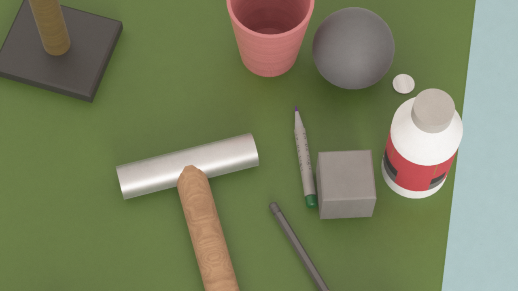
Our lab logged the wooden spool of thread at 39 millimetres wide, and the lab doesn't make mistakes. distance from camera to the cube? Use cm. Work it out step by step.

Actual span ≈ 4.4 cm
Edges: (316, 185), (374, 182)
Span in the image = √((374 - 316)² + (185 - 182)²) = 58 px
Focal length ≈ 1150 px
Distance = focal length × actual span / span in the image = 1150 × 4.4 / 58 = 87.2 cm
